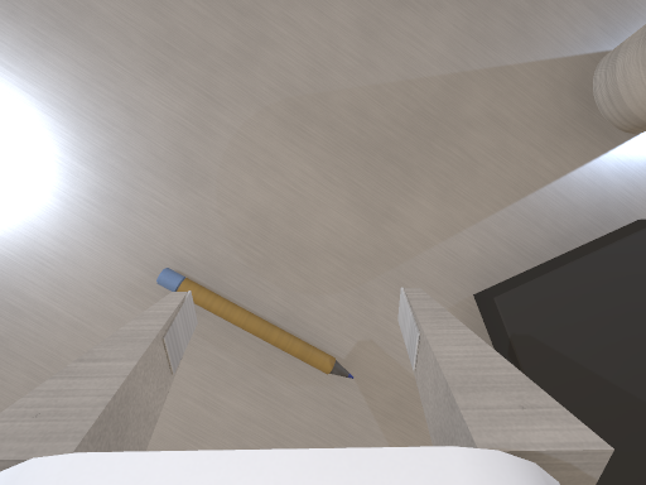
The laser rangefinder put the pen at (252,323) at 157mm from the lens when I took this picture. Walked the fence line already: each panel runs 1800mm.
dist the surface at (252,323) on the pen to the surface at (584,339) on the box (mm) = 154
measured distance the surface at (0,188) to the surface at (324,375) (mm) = 160
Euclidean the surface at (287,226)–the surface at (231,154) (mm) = 42
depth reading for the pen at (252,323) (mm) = 157
